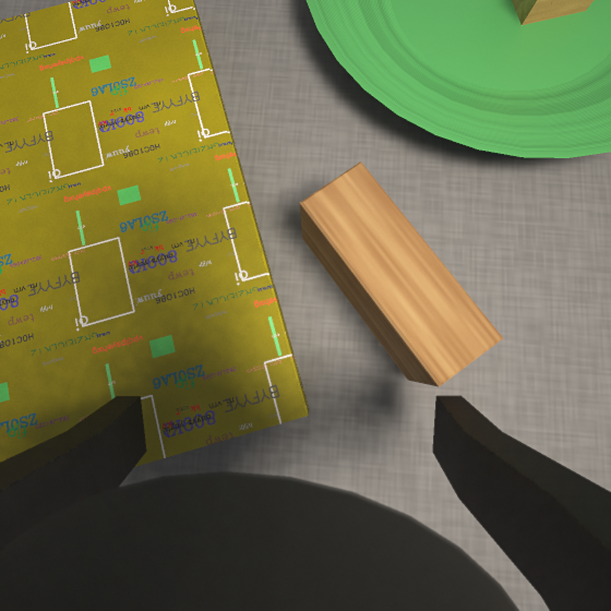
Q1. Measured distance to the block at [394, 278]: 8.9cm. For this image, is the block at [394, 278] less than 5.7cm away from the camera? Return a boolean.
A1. False

